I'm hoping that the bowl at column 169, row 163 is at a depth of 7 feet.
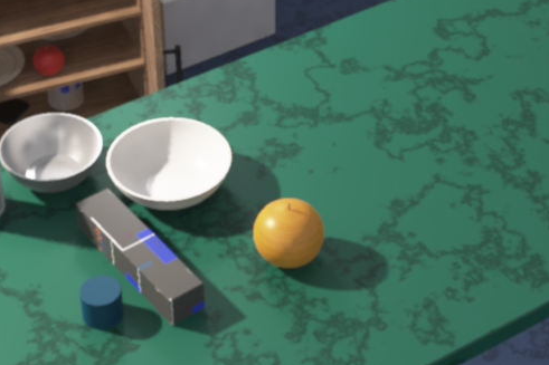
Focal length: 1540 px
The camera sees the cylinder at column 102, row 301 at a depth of 6 feet.
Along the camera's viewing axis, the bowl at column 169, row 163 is 6 feet out.
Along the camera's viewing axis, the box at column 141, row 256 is 6 feet out.
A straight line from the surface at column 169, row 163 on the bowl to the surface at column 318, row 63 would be 1 foot long.
